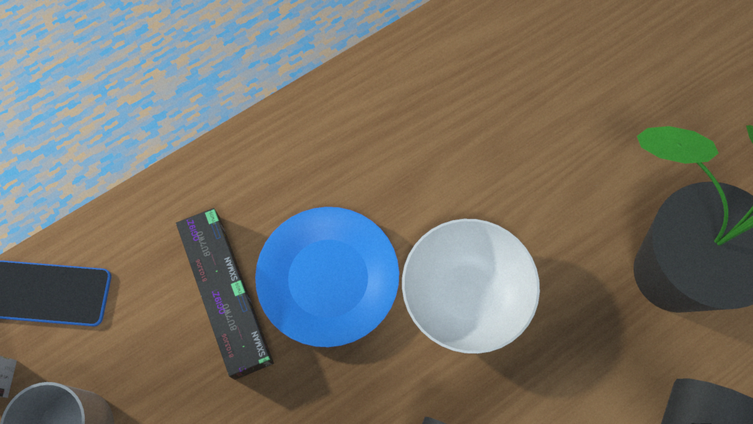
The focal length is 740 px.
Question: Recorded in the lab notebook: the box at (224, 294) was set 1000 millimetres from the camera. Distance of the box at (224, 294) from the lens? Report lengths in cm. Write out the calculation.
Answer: Depth ≈ 100.0 cm (your figure)
There's nothing to calculate: the depth is 100.0 cm.
